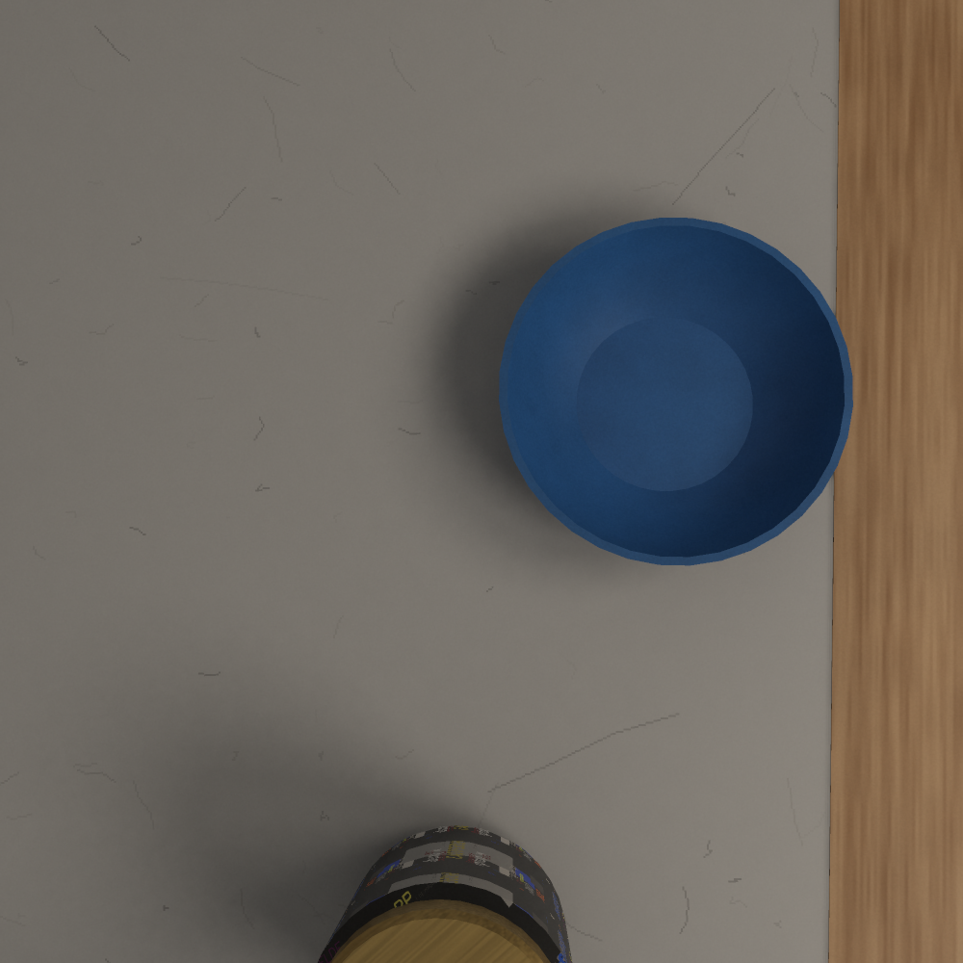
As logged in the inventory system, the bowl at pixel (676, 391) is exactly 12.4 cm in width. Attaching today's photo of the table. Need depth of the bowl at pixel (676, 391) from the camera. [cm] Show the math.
Actual span ≈ 12.4 cm (your figure)
Opposite edges: (499, 391), (852, 391)
Apparent span = 852 − 499 = 353 px
Focal length ≈ 1220 px
Depth = focal length × actual span ÷ apparent span = 1220 × 12.4 ÷ 353 = 42.9 cm
